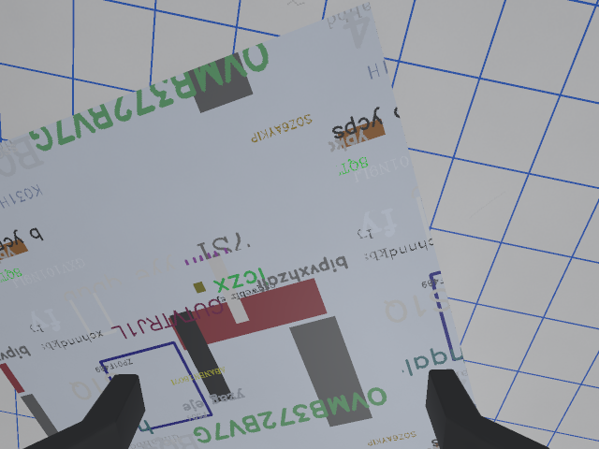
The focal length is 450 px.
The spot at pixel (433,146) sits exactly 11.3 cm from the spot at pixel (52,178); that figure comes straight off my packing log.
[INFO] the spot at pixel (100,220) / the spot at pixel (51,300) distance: 3.7 cm
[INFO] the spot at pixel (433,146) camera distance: 12.5 cm
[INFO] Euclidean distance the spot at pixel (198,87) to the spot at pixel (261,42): 2.1 cm
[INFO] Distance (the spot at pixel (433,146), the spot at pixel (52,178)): 11.3 cm
